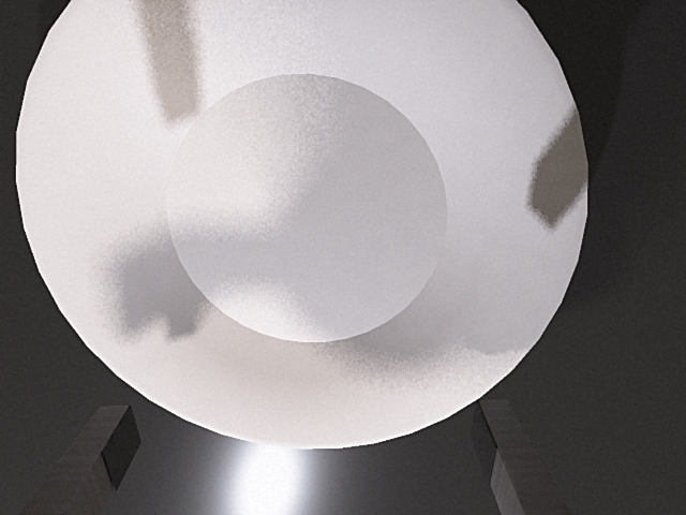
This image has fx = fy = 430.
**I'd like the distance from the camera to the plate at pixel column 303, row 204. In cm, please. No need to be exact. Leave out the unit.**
14

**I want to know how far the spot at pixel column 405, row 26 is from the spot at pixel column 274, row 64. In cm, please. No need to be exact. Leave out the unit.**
4

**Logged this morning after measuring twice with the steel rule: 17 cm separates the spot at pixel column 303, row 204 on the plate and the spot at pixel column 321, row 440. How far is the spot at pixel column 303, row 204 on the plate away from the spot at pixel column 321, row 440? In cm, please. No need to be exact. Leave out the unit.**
17

